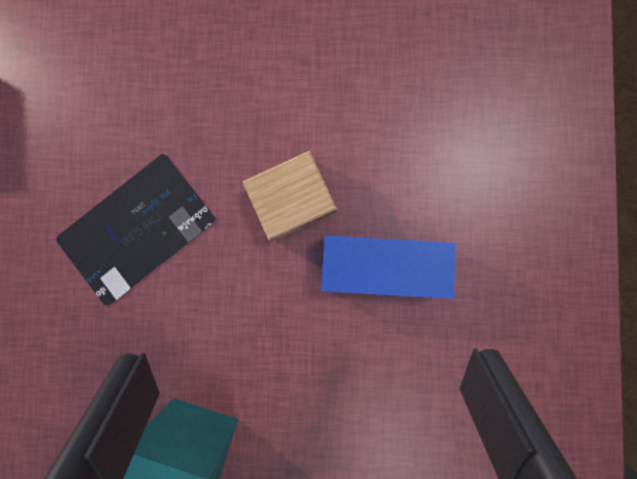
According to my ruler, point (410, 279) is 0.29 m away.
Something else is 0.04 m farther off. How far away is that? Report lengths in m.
0.33
